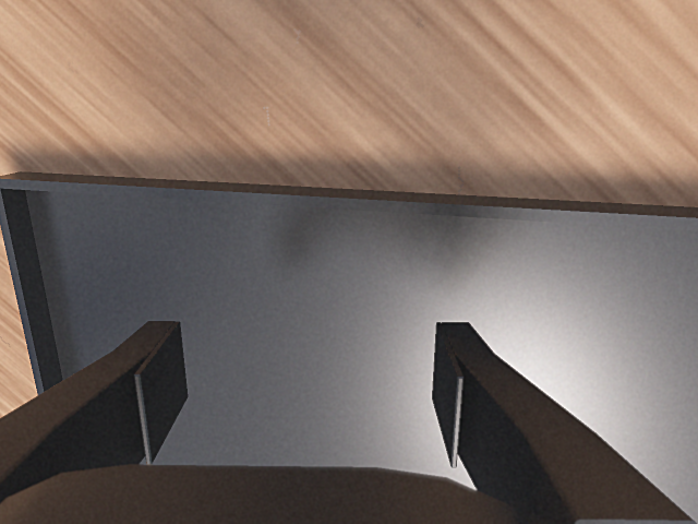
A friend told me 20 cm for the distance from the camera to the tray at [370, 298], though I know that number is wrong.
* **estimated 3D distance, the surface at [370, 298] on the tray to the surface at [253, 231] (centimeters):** 4.4
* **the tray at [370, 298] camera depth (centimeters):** 16.8
